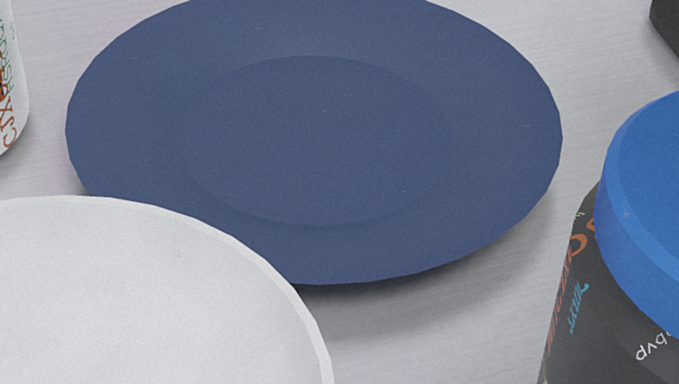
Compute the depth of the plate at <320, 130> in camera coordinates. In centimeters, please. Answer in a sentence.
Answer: The camera is separated from the plate at <320, 130> by 42.6 centimeters.
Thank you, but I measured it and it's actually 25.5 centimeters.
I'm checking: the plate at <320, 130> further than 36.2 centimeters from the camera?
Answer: No.
